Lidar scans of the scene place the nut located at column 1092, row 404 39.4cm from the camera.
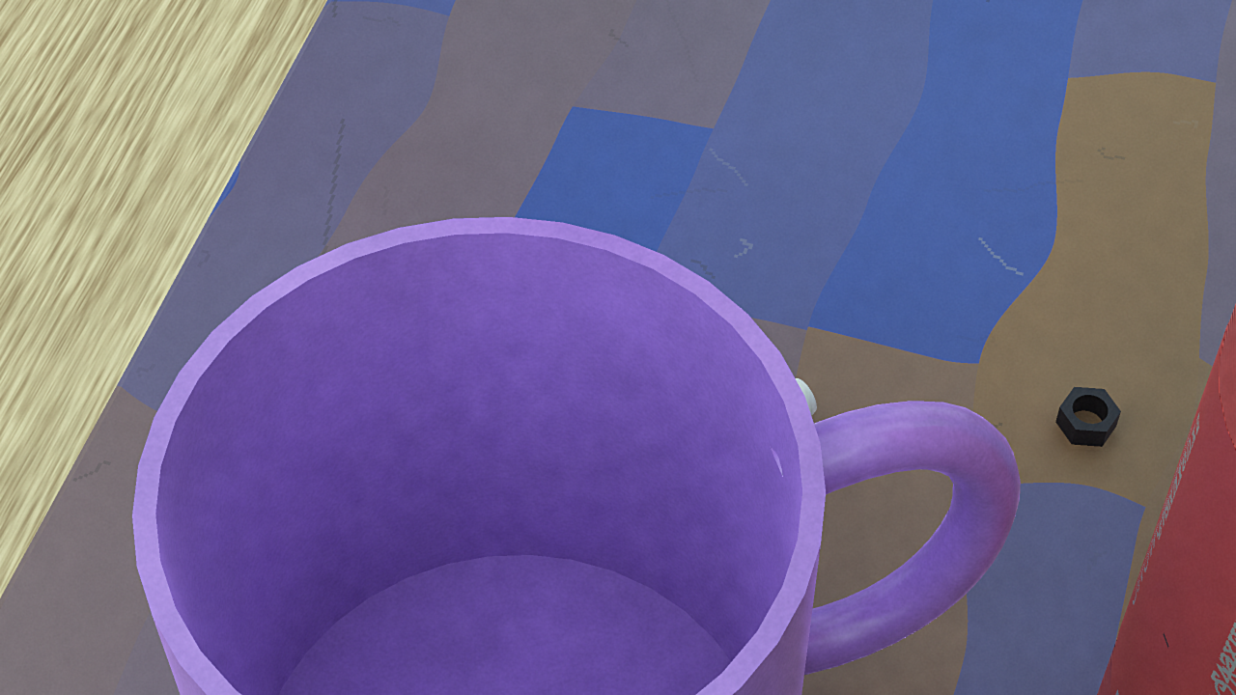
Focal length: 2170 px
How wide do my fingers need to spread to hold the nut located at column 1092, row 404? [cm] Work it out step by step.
Distance = 39.4 cm (given)
Opposite edges: (1064, 400), (1110, 433)
Span in pixels = sqrt((1110 - 1064)**2 + (433 - 400)**2) = 57 px
Actual span = distance * span in pixels / focal length = 39.4 * 57 / 2170 = 1.0 cm
